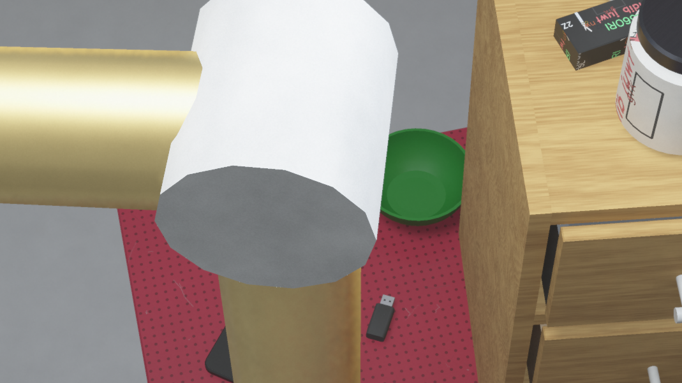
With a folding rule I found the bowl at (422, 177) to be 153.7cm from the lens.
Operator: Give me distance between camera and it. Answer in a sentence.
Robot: Measured from the camera, the bowl at (422, 177) is 153.7cm away.
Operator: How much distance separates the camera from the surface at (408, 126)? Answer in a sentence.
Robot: Measured from the camera, the surface at (408, 126) is 240.1cm away.
